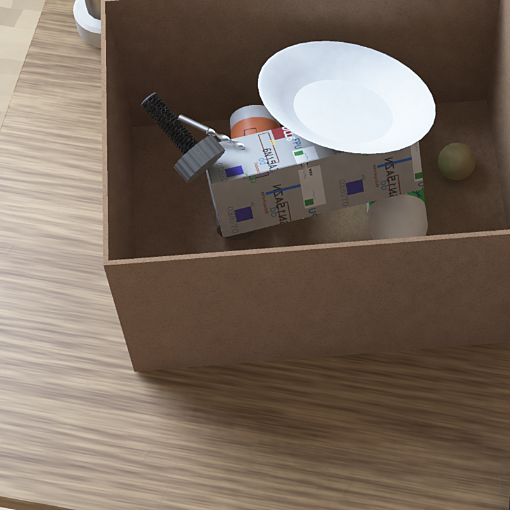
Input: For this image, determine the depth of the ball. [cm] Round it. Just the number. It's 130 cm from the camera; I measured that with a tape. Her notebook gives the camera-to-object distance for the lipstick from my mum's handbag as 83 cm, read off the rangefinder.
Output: 130
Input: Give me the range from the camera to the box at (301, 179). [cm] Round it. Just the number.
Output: 119
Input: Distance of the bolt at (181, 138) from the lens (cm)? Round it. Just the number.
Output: 117
